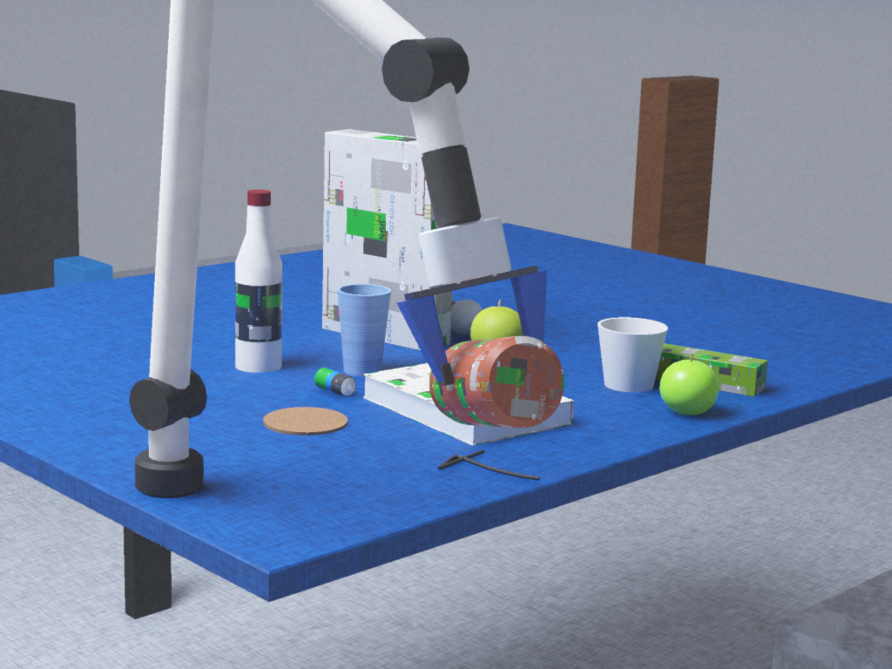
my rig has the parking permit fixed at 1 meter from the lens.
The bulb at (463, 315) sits 2.19 meters from the camera.
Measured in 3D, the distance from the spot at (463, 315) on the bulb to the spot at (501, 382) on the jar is 0.94 meters.
